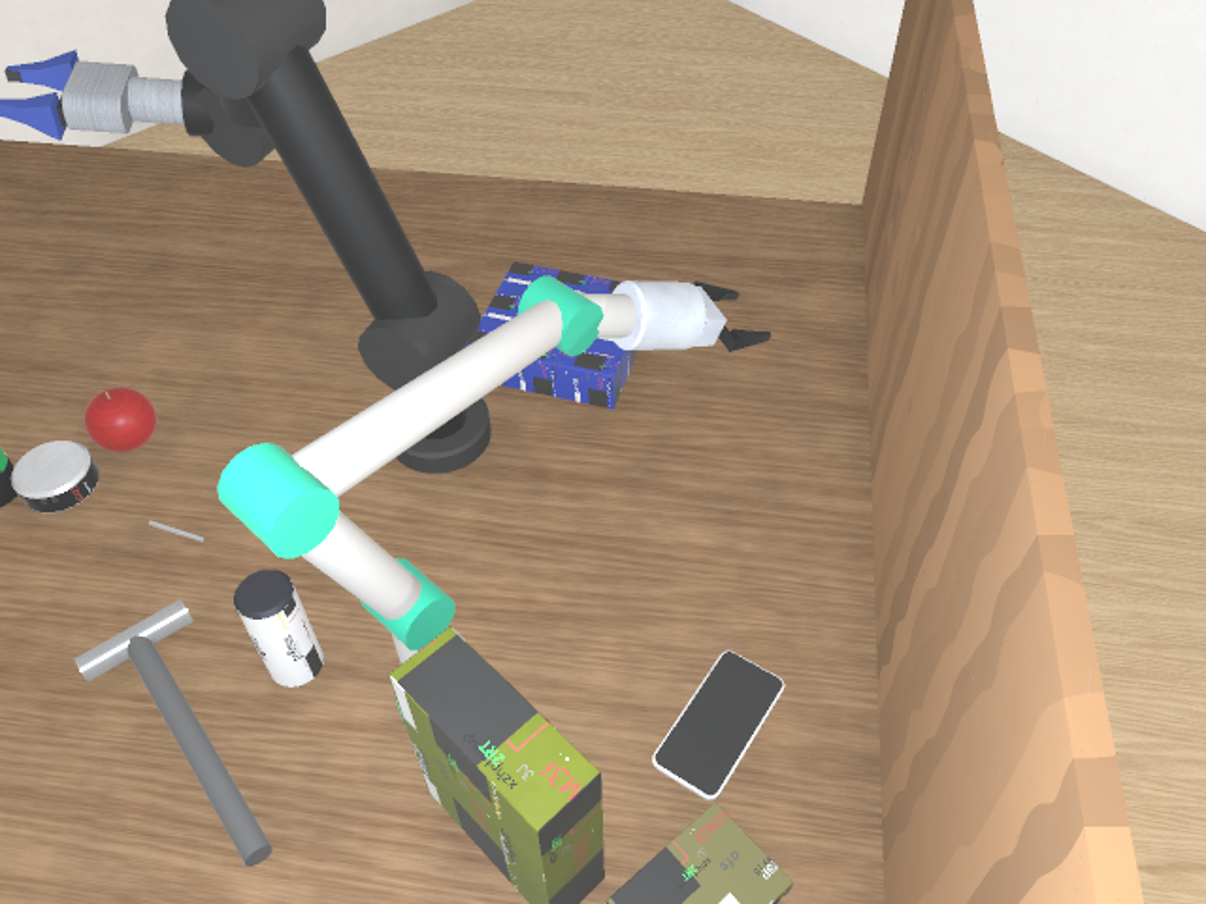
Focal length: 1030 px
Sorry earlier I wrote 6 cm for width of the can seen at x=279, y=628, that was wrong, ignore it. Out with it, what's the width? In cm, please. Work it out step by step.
Distance ≈ 94.4 cm
Endpoints: (252, 642), (306, 615)
Size in the image = √((306 − 252)² + (642 − 615)²) = 60 px
Physical size = distance × size in the image ÷ focal length = 94.4 × 60 ÷ 1030 = 5.5 cm
